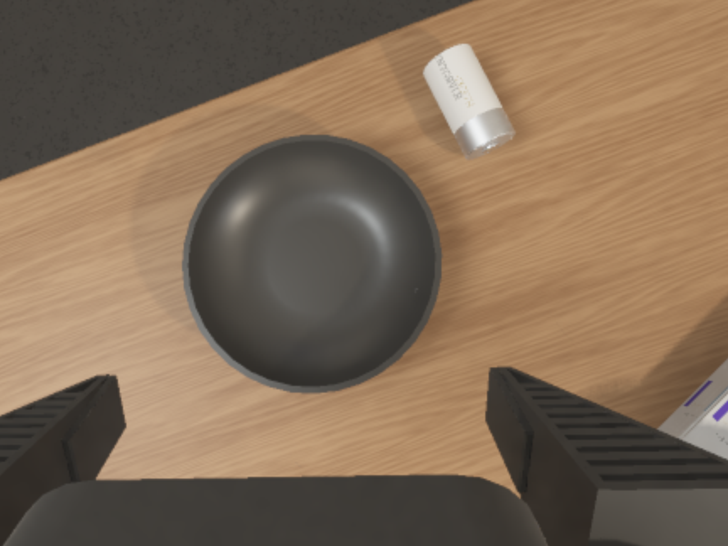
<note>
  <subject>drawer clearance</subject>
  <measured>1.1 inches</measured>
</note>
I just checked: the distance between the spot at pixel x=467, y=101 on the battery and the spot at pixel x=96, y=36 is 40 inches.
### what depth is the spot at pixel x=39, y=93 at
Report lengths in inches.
38 inches.

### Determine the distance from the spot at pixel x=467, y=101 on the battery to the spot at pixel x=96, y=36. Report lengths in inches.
40 inches.

